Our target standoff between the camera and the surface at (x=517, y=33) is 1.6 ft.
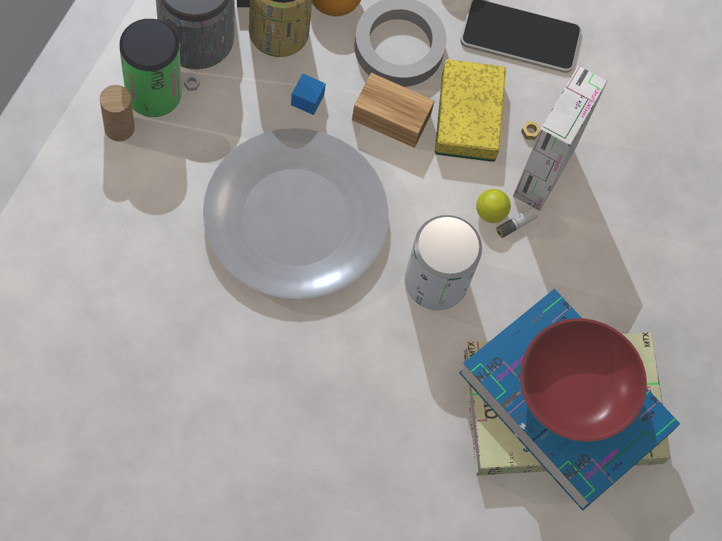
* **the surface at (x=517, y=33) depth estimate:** 6.3 ft
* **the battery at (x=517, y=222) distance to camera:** 6 ft
